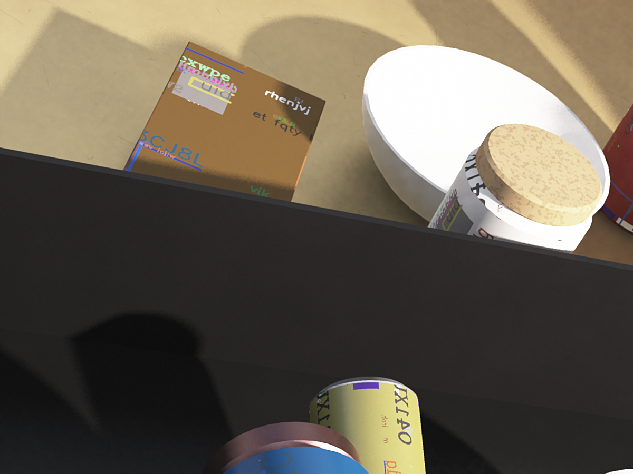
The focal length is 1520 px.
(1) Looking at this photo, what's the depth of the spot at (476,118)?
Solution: ~107.6 cm
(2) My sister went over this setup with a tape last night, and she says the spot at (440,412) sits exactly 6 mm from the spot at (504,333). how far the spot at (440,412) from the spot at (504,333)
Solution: About 6 cm, going by the photo. Is 6 mm a typo?
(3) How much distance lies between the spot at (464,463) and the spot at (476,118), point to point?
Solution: ~31.2 cm
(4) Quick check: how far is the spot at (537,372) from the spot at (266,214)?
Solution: ~21.4 cm
